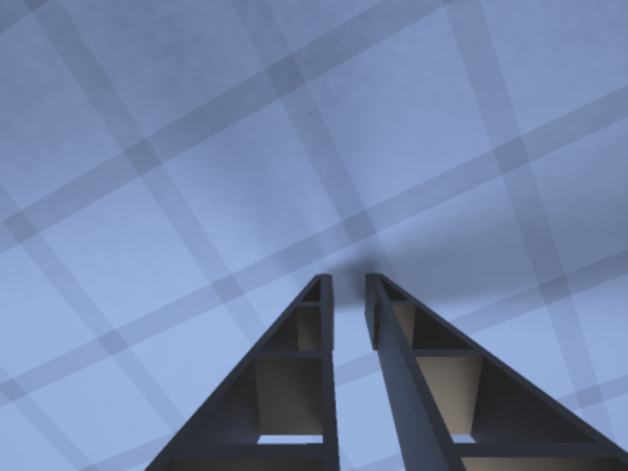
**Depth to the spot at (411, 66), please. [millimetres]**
about 101 millimetres

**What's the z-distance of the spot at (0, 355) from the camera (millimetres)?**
about 138 millimetres

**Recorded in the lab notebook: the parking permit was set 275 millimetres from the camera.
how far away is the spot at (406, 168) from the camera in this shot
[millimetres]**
about 111 millimetres

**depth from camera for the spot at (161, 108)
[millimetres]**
about 107 millimetres

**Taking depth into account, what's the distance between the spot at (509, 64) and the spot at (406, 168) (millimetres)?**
about 42 millimetres

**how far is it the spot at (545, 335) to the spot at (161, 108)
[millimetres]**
about 160 millimetres

